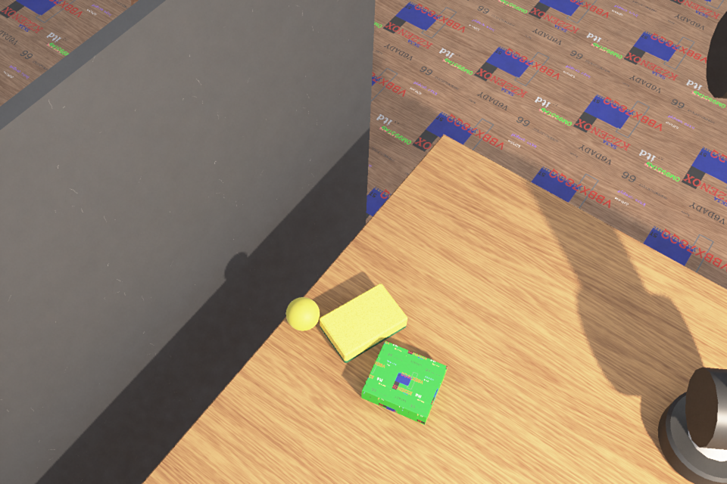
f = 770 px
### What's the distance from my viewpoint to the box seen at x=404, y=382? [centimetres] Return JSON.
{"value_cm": 93.5}

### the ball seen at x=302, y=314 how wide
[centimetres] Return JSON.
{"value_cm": 4.1}

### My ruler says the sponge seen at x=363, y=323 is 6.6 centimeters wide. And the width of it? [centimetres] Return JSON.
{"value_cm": 6.6}

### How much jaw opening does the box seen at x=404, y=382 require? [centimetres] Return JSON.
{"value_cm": 8.3}

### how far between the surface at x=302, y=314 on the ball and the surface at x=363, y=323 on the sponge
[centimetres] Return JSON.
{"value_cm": 7.7}

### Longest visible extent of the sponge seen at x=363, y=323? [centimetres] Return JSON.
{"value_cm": 9.7}

